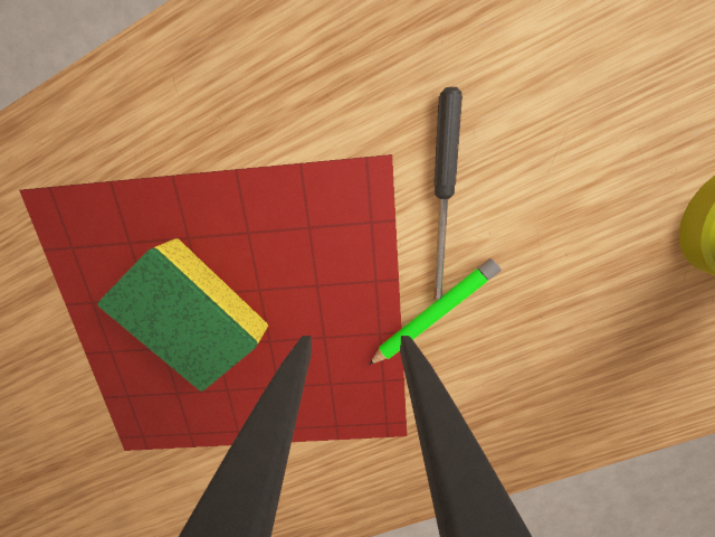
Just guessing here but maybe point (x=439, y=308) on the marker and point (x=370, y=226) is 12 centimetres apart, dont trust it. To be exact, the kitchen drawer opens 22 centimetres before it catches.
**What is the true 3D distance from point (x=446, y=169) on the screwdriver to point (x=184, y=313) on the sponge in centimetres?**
21.9 cm

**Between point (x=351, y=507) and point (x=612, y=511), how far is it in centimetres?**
198.9 cm

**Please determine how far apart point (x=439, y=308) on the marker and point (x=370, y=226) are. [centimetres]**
8.7 cm

